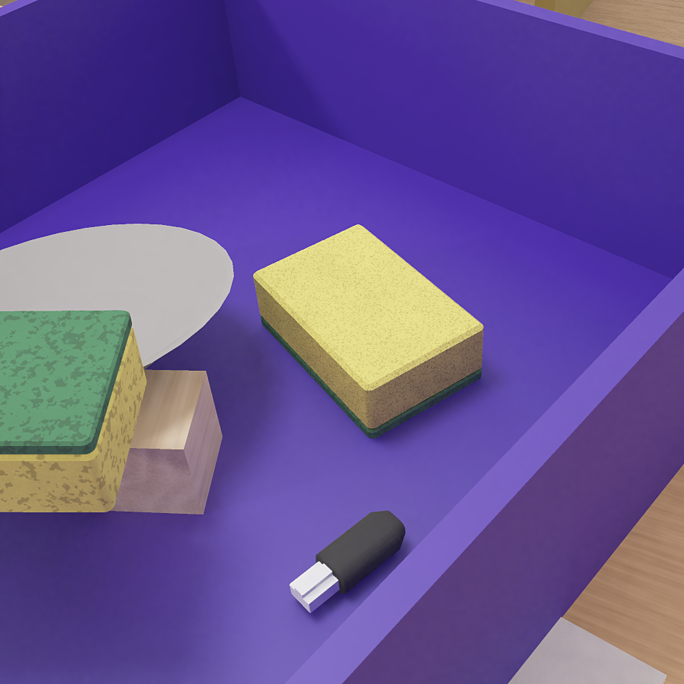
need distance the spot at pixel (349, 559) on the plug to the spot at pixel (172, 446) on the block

0.082 metres.

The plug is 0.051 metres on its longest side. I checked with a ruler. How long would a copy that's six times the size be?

0.306 metres.

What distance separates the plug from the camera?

0.352 metres.

